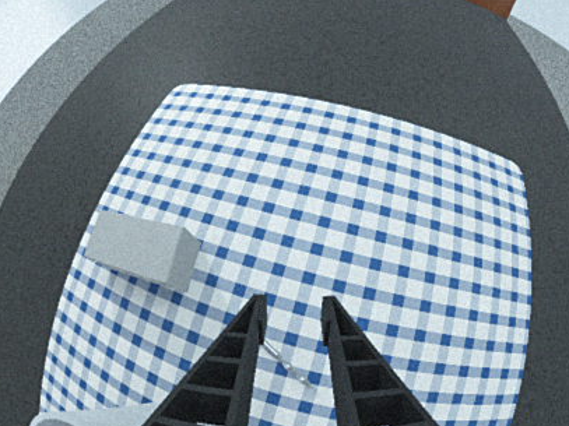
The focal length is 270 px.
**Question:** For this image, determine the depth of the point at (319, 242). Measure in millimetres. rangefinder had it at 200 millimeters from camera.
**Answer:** That's 200 millimeters.

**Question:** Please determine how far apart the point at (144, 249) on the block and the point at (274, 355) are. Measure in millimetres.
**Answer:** Straight line: 114 millimeters.

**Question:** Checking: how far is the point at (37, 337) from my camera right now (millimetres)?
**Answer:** It's 176 millimeters away.

